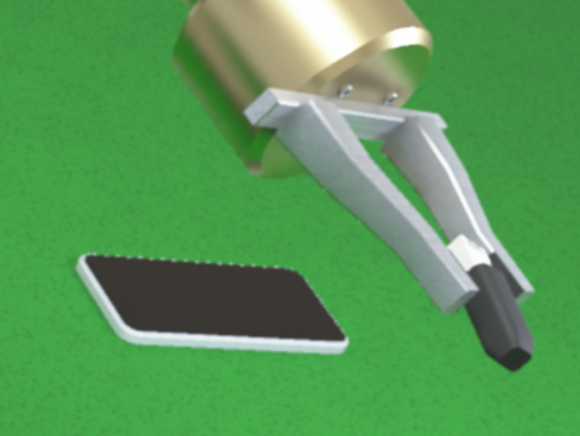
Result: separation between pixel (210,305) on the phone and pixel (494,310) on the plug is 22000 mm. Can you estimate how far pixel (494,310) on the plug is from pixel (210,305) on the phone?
It looks closer to 687 mm, so I'd double-check that 22000 mm.
